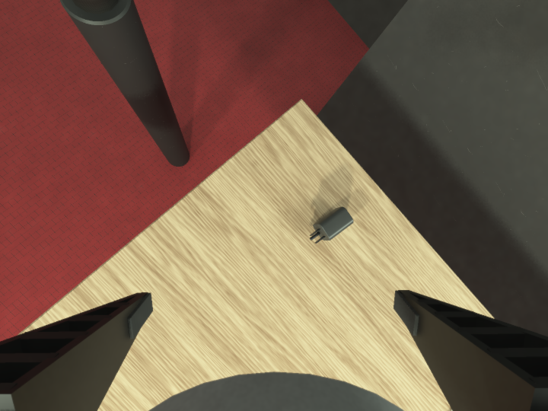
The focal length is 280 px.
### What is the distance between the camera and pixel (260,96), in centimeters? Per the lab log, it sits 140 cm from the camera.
140

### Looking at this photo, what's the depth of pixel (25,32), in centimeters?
122.4

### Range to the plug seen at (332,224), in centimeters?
44.3

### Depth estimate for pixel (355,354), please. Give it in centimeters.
46.7

